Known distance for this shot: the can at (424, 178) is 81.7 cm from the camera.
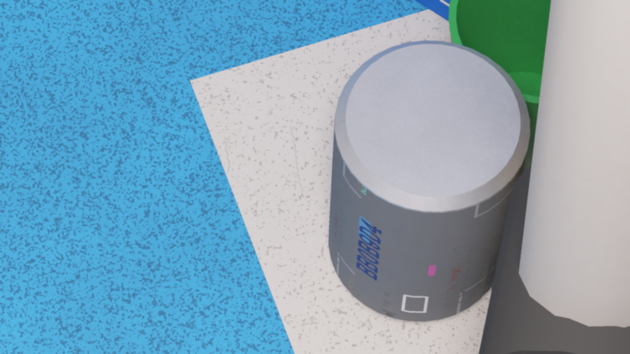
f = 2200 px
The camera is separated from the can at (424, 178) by 81.7 cm.
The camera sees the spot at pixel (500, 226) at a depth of 85.7 cm.
